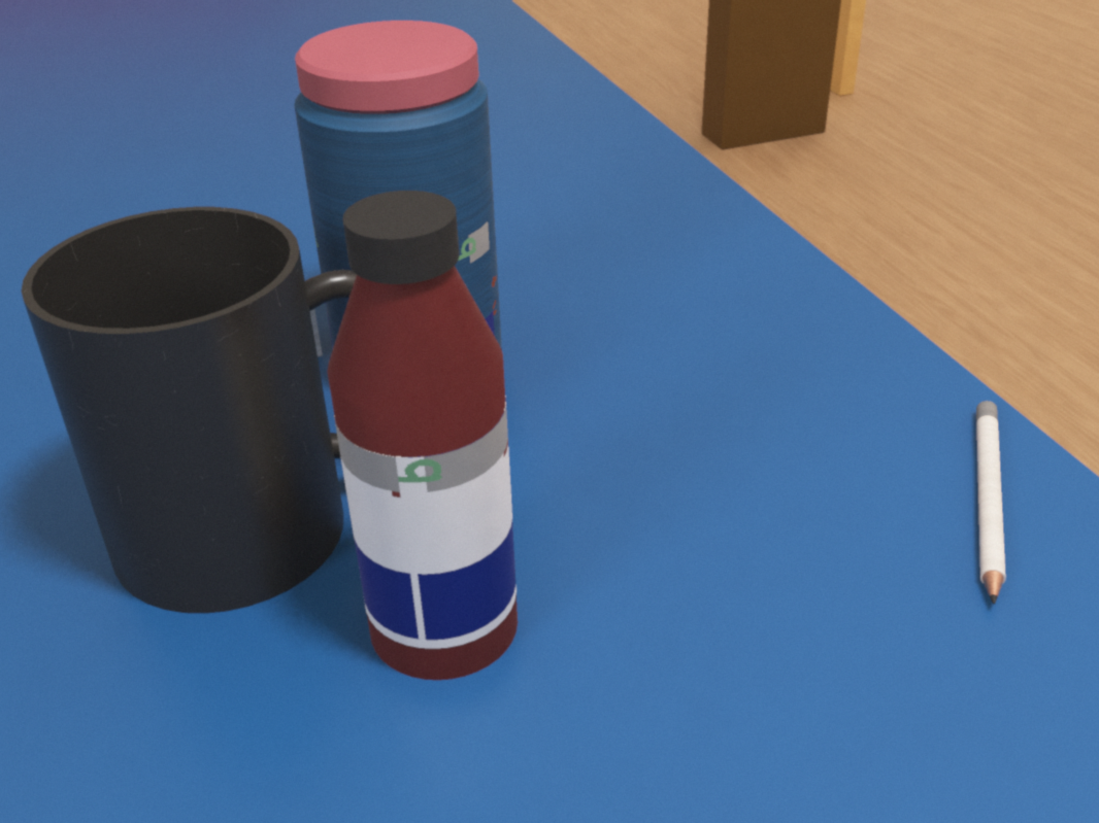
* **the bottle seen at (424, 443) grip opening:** 4.9 centimeters
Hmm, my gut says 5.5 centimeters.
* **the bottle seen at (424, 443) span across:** 4.9 centimeters
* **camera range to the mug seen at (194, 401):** 34.6 centimeters
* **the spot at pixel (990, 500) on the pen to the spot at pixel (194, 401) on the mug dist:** 28.7 centimeters
